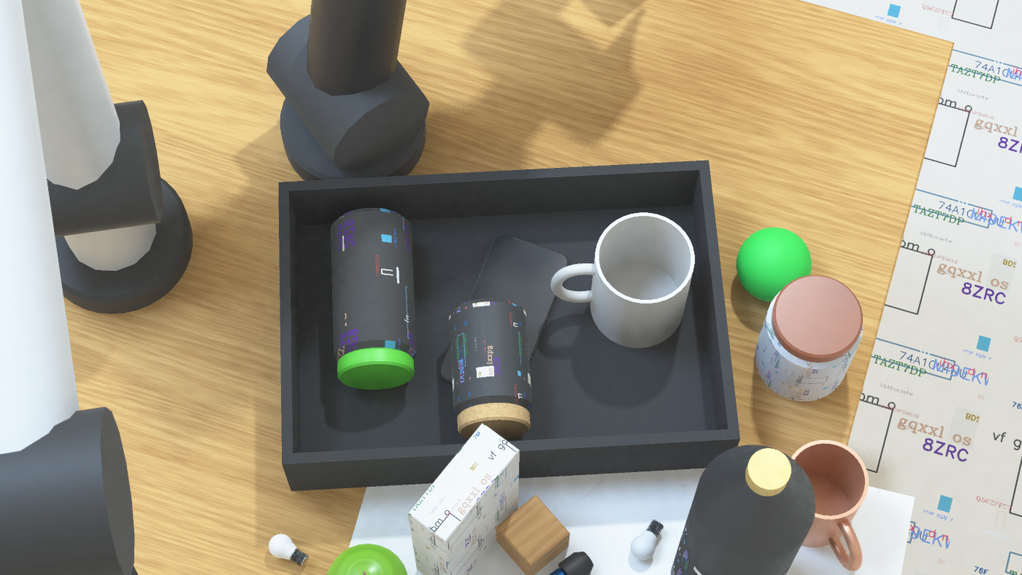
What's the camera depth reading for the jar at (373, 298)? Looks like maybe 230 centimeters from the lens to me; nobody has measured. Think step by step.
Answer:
Real span ≈ 15.8 cm
Endpoints: (370, 208), (376, 388)
Apparent span = sqrt((376 - 370)^2 + (388 - 208)^2) = 180 px
Focal length ≈ 1900 px
Distance = focal length * real span / apparent span = 1900 * 15.8 / 180 = 166.8 cm
